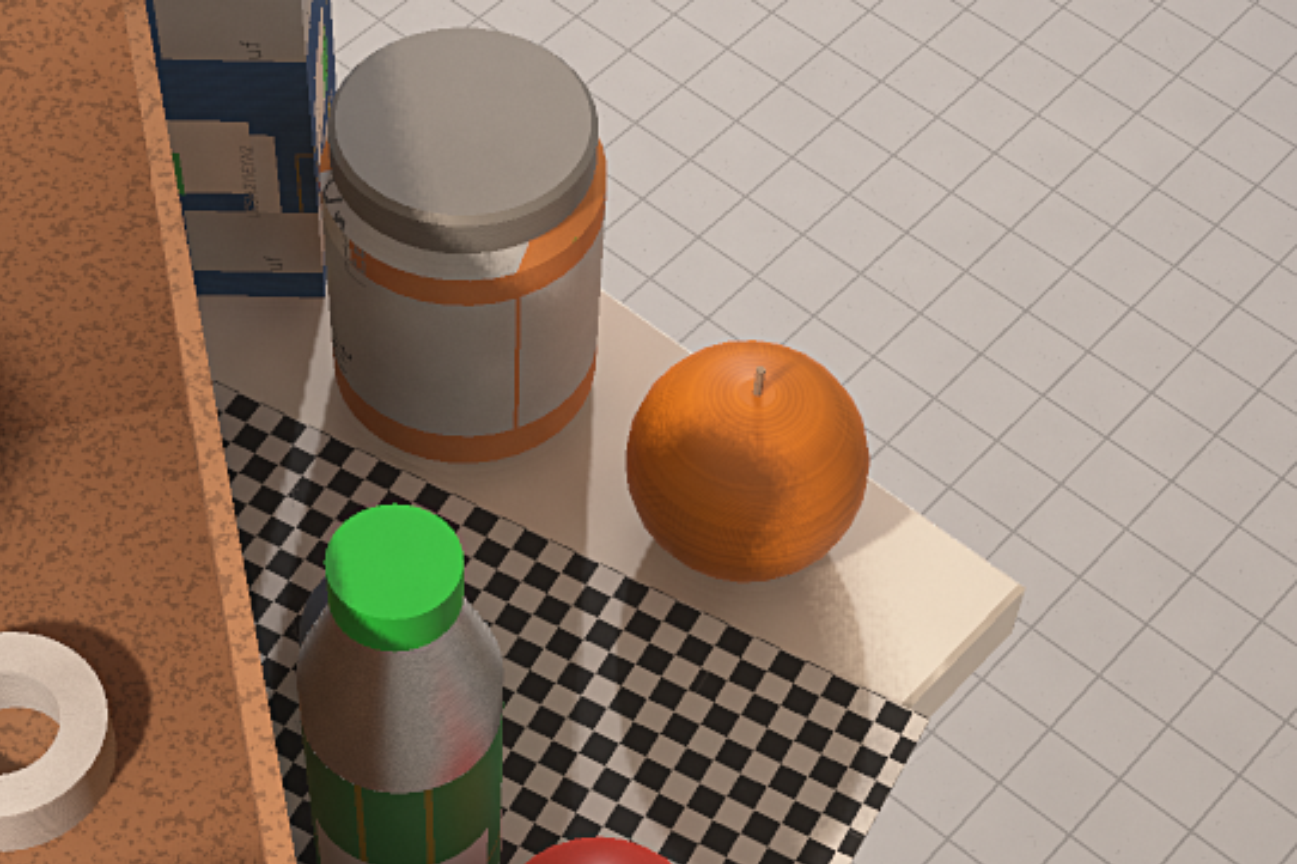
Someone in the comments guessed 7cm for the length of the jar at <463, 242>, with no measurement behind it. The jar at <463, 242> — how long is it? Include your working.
Distance from the camera ≈ 70.8 cm
Endpoints: (463, 29), (463, 460)
Apparent size = 460 − 29 = 431 px
Focal length ≈ 2500 px
Physical size = distance from the camera × apparent size ÷ focal length = 70.8 × 431 ÷ 2500 = 12.2 cm
